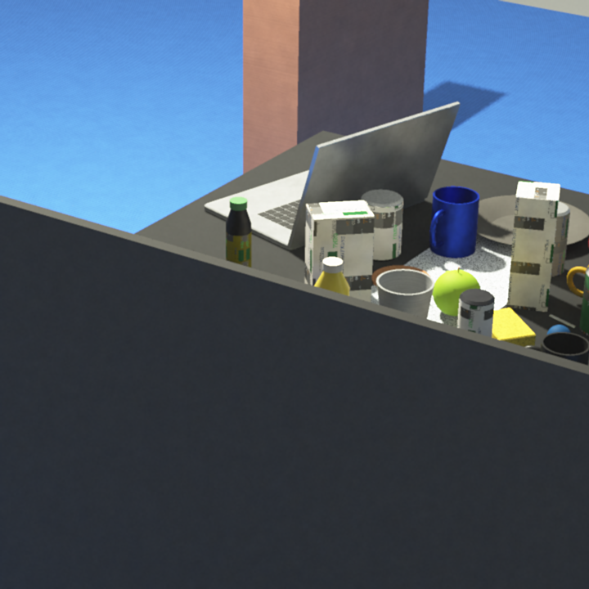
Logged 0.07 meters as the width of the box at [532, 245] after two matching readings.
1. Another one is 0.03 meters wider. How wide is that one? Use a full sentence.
That would be 0.1 meters.
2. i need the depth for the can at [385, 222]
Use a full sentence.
The depth of the can at [385, 222] is 2.72 meters.
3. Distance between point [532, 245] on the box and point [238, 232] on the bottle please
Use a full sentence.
The distance from point [532, 245] on the box to point [238, 232] on the bottle is 0.52 meters.
